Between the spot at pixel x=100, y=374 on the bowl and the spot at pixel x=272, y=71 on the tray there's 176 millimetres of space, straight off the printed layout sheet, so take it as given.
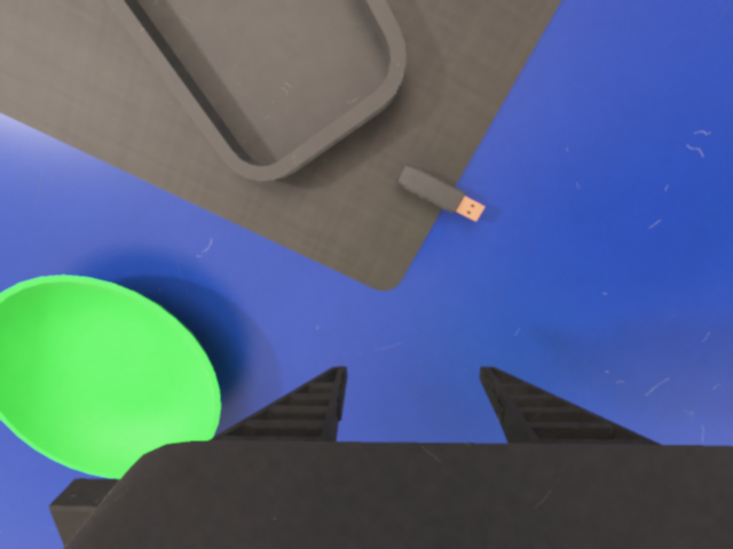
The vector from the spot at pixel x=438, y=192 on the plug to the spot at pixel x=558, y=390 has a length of 129 millimetres.
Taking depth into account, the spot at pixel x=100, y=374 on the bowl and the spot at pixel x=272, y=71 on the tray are 176 millimetres apart.
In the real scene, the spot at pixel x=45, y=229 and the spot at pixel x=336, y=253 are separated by 136 millimetres, point to point.
